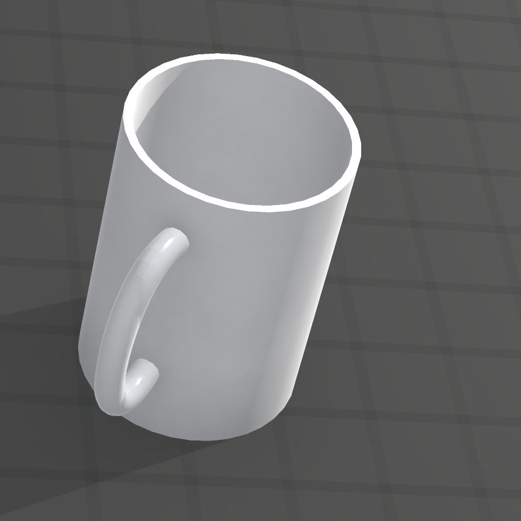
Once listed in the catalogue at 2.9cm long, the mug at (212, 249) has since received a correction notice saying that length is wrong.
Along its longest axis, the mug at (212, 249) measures 13.2cm.
